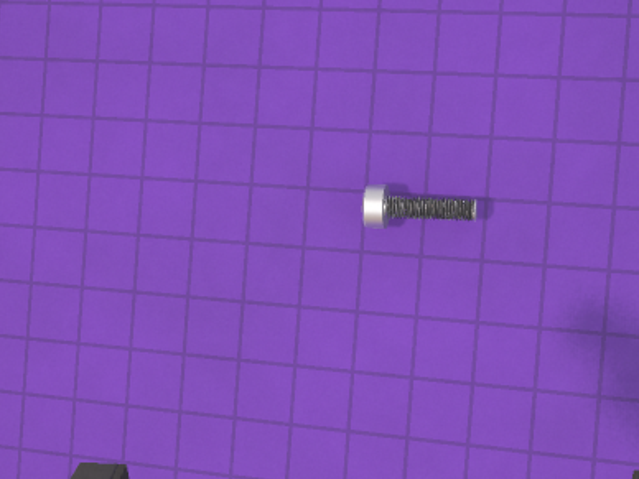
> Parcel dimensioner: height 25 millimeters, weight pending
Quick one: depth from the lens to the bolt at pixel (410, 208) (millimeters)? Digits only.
265
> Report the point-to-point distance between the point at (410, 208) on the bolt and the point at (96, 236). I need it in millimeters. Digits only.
123
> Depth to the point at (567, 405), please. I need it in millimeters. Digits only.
259
